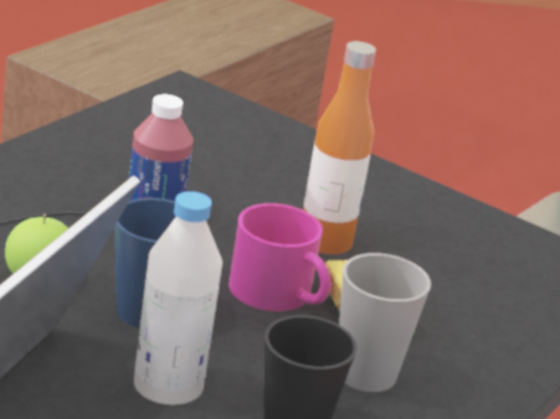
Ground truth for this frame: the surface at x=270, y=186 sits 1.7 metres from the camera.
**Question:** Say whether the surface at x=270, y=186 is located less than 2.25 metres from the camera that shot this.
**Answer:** yes

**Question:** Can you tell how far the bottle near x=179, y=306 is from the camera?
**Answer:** It's 1.27 metres away.

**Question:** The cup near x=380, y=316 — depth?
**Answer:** Depth: 1.33 metres.

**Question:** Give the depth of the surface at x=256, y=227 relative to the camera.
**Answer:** The camera is 1.51 metres from the surface at x=256, y=227.

